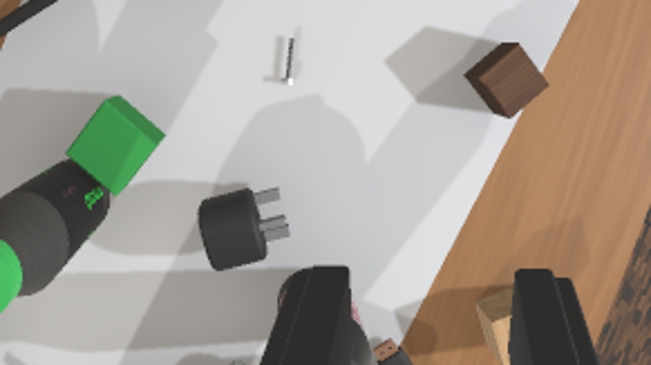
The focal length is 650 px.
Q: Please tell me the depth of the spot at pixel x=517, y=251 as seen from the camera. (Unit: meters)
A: 0.4 m.
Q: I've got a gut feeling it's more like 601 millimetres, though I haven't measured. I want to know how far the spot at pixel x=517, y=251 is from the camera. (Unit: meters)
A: 0.4 m.
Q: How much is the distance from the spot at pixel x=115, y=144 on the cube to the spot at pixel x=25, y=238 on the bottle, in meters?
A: 0.088 m.
